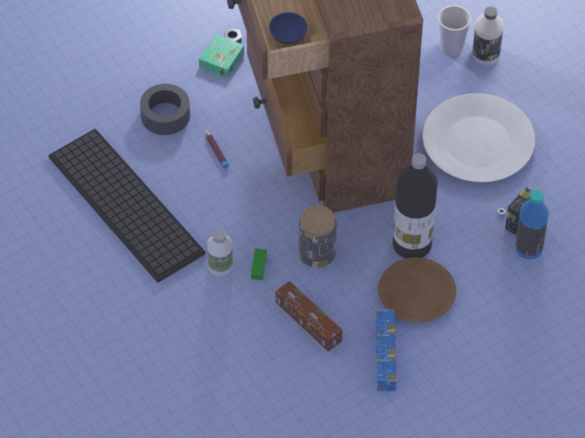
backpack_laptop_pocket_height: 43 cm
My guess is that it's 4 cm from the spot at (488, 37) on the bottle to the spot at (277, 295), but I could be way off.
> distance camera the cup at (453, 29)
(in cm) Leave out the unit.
538
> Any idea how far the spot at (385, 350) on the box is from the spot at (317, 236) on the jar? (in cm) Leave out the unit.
29
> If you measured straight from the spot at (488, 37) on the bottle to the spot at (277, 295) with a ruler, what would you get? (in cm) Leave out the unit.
84
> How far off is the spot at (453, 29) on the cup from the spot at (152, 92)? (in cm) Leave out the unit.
71
